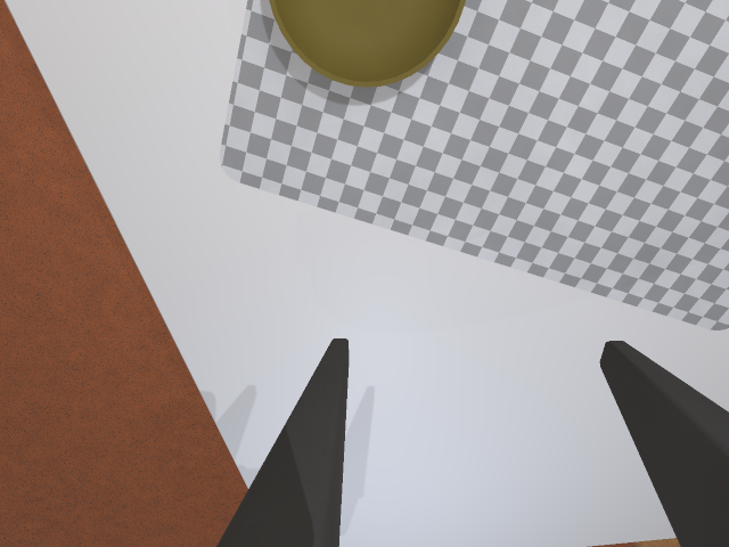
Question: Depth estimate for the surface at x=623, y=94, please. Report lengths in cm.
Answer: around 31.2 cm

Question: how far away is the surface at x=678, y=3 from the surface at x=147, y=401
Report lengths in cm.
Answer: around 177.2 cm

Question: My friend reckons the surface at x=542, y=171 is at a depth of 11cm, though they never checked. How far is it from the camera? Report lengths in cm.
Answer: around 33.9 cm

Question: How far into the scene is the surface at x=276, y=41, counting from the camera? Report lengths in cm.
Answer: around 29.9 cm

